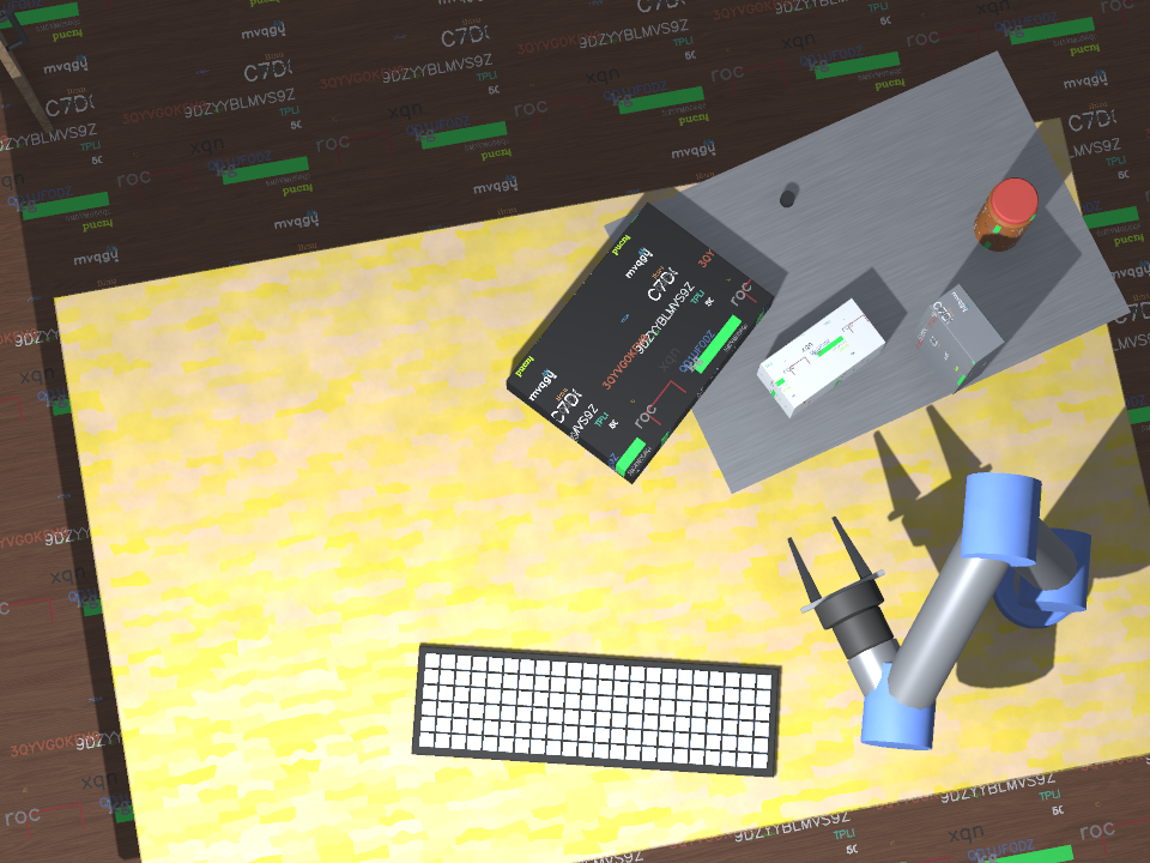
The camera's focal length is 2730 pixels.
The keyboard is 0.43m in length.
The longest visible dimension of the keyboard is 0.43m.
